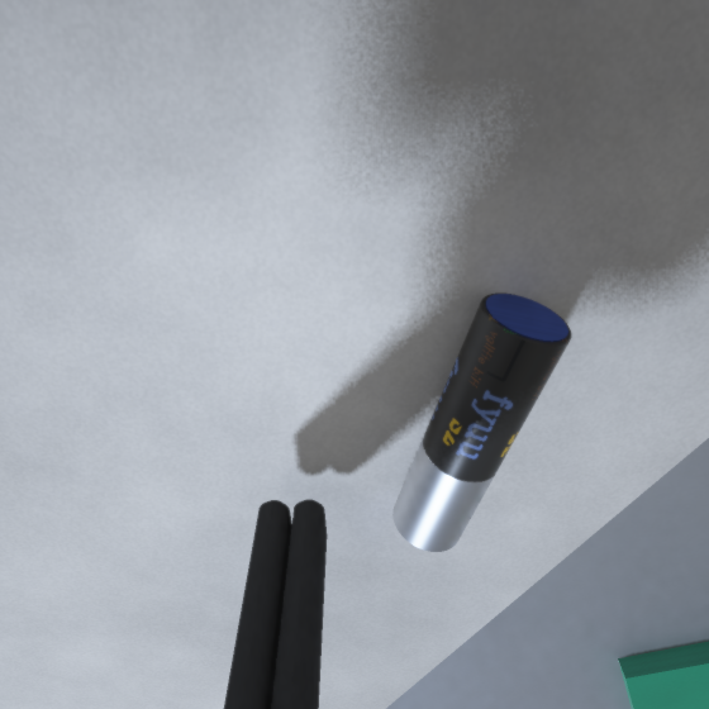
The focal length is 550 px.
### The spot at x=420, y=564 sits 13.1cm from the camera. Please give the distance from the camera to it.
13.1cm

